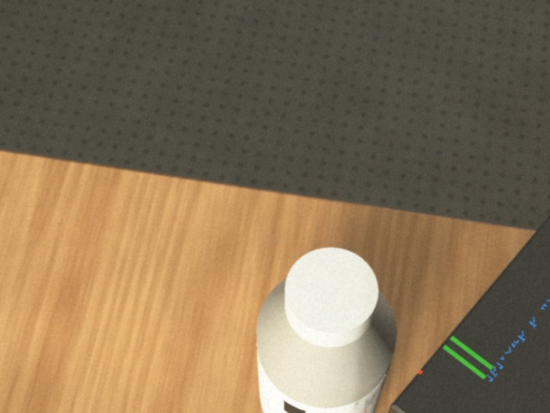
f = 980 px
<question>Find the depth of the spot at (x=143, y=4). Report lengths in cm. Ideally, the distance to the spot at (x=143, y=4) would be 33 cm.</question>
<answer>161.2 cm</answer>
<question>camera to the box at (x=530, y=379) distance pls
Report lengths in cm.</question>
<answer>23 cm</answer>
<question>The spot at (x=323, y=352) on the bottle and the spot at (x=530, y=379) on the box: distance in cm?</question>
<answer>10.4 cm</answer>
